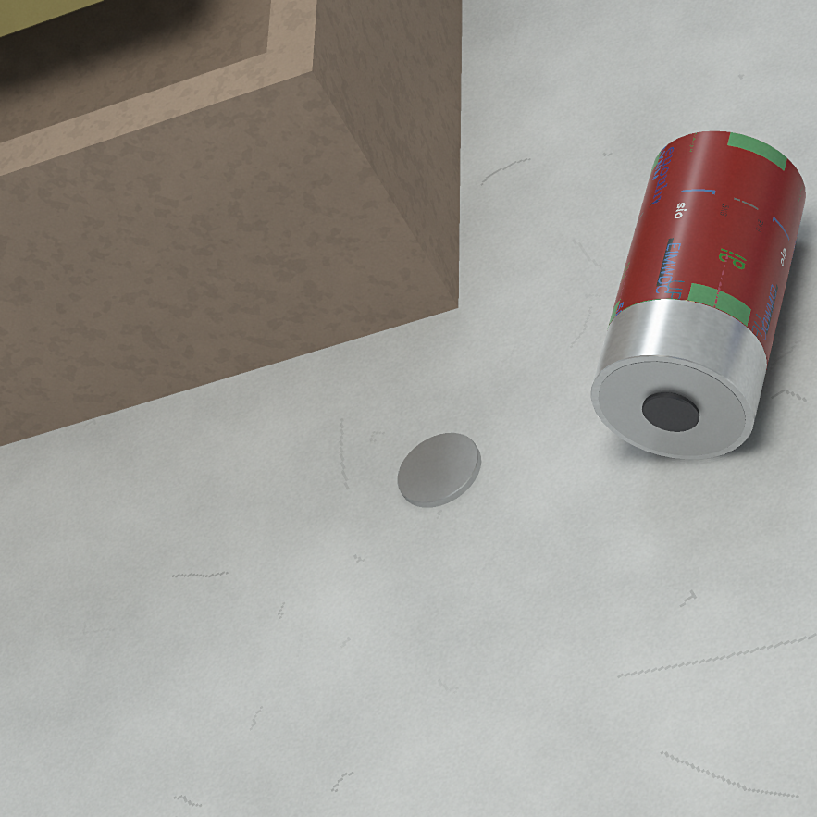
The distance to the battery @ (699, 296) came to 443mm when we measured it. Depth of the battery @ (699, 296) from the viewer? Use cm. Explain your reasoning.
Depth ≈ 44.3 cm, as given
So the depth is 44.3 cm.
